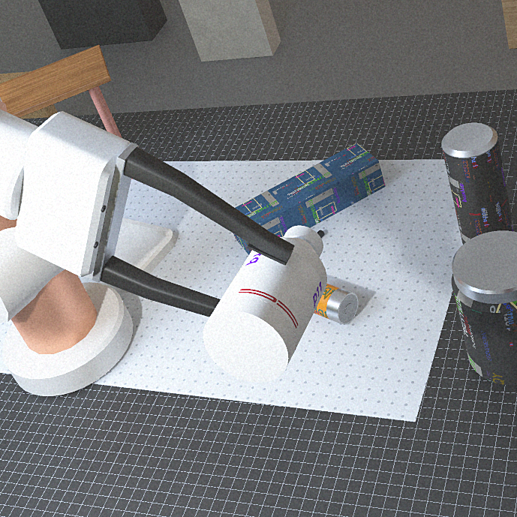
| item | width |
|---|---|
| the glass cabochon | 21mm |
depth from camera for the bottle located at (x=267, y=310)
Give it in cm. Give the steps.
Real size ≈ 5.6 cm
Edges: (232, 282), (309, 321)
Apparent size = √((309 − 232)² + (321 − 282)²) = 86 px
Focal length ≈ 950 px
Distance from the camera = focal length × real size ÷ apparent size = 950 × 5.6 ÷ 86 = 61.9 cm
